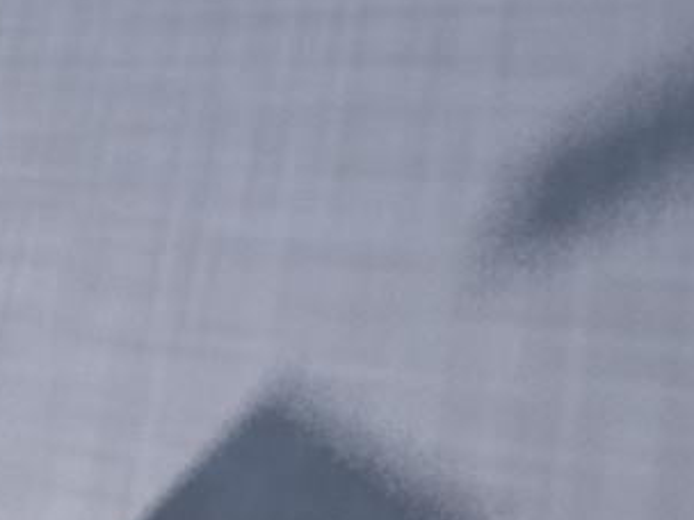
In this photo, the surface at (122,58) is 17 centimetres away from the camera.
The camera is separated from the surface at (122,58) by 17 centimetres.
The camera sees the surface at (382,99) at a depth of 15.6 centimetres.
